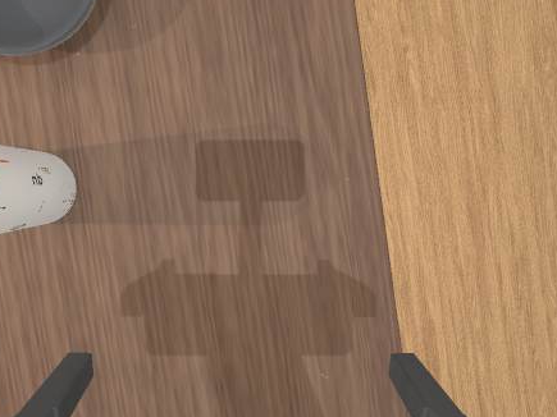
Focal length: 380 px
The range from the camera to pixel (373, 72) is 128.7cm.
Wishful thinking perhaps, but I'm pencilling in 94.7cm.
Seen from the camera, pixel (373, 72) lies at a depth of 128.7cm.
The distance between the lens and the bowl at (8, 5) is 31.4cm.
